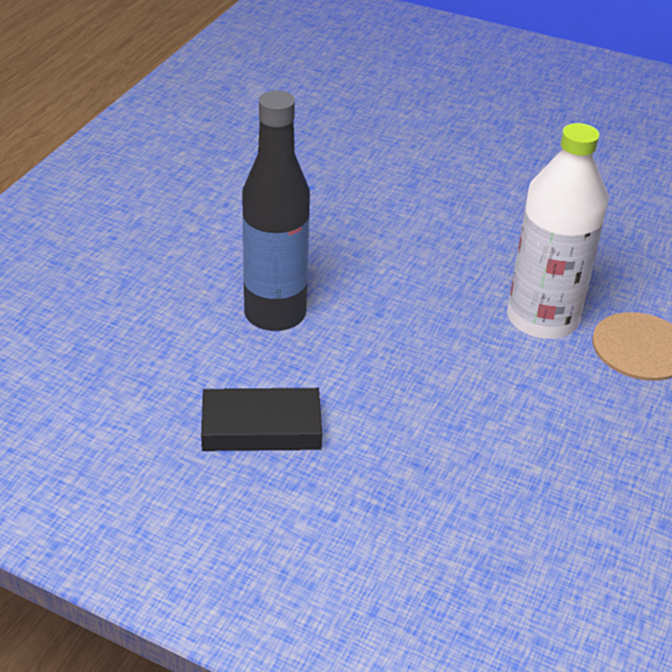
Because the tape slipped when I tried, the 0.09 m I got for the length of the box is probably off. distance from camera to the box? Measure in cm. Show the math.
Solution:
Physical size ≈ 10.0 cm
Edges: (201, 420), (320, 418)
Size in the image = √((320 - 201)² + (420 - 418)²) = 119 px
Focal length ≈ 1160 px
Distance from the camera = focal length × physical size / size in the image = 1160 × 10.0 / 119 = 97.5 cm
